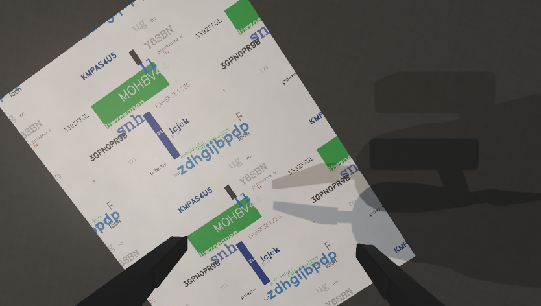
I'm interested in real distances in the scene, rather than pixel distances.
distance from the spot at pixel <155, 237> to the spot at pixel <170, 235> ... 0.5 inches
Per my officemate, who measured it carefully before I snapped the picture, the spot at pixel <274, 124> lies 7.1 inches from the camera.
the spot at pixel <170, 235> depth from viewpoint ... 7.4 inches
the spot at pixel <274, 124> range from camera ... 7.1 inches
